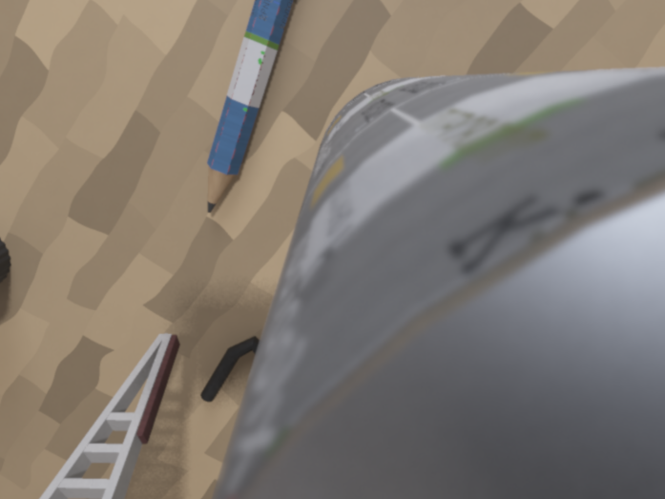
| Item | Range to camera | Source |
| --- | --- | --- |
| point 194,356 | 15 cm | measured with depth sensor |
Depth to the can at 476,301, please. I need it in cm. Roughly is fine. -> ~1 cm.
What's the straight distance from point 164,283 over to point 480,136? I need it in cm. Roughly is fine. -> ~13 cm.
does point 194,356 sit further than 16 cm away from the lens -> No.
